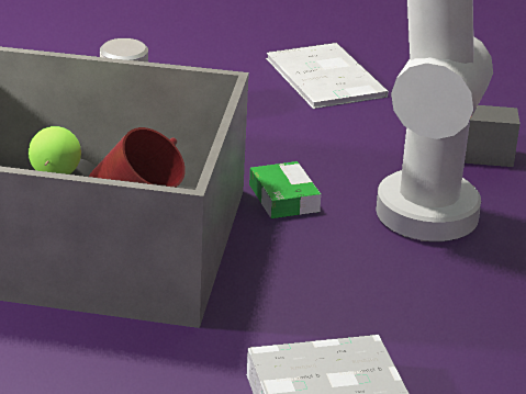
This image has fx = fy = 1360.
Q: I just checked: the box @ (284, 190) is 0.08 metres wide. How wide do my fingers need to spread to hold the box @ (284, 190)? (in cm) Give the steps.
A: Actual span = 8.0 cm (as stated)
So the width is 8.0 cm.
